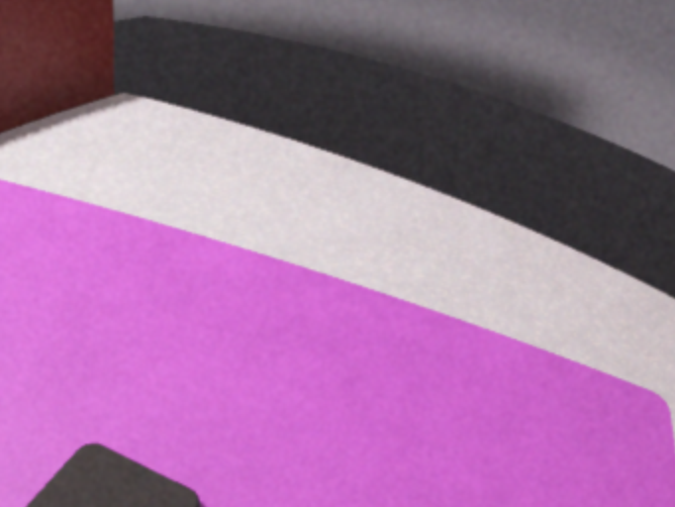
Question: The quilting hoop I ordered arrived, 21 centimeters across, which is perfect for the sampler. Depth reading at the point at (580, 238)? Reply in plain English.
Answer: 236.4 centimeters.

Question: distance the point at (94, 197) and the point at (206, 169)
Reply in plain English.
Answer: I get 11.8 centimeters.

